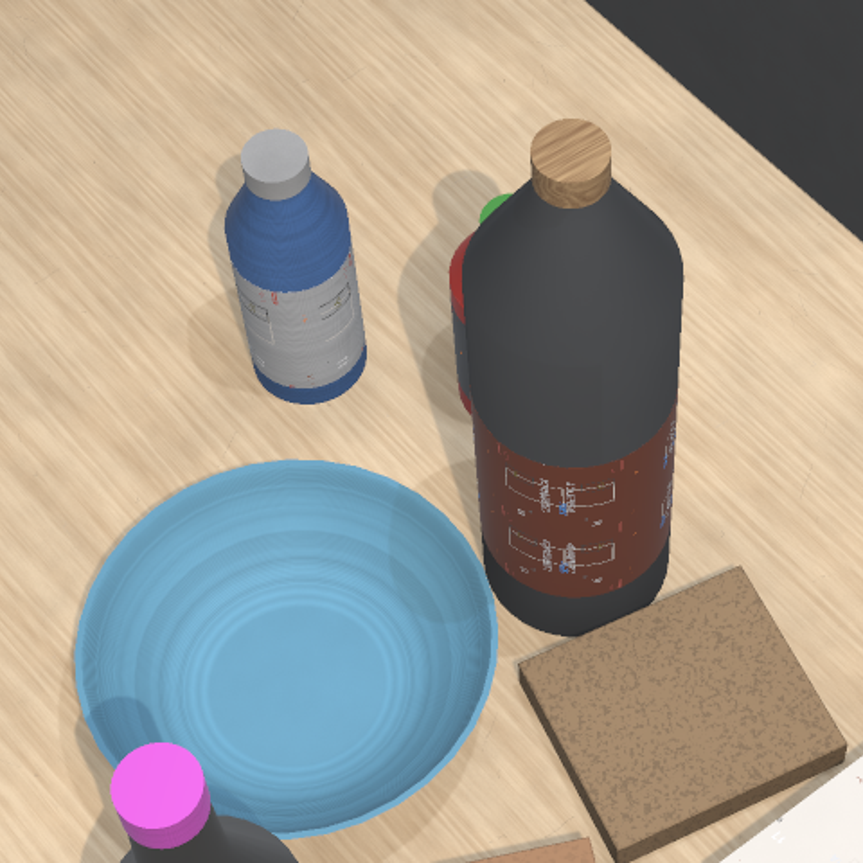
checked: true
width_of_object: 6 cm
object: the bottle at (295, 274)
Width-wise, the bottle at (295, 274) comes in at 6 cm.
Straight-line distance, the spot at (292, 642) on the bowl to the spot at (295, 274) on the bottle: 18.8 cm.
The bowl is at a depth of 128.1 cm.
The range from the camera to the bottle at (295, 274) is 125.7 cm.
